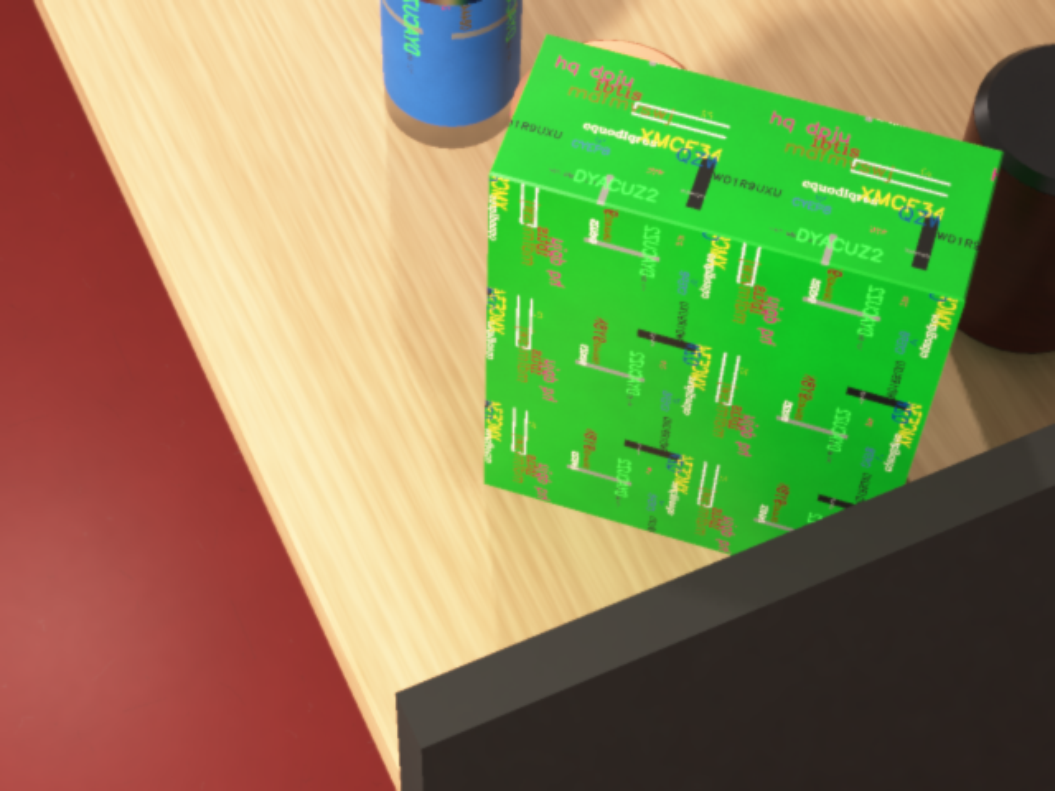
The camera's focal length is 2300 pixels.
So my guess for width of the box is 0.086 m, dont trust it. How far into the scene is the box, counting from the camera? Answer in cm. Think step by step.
Actual size ≈ 15.0 cm
Edge pixels: (489, 255), (940, 372)
Apparent size = √((940 − 489)² + (372 − 255)²) = 466 px
Depth = focal length × actual size ÷ apparent size = 2300 × 15.0 ÷ 466 = 74.0 cm
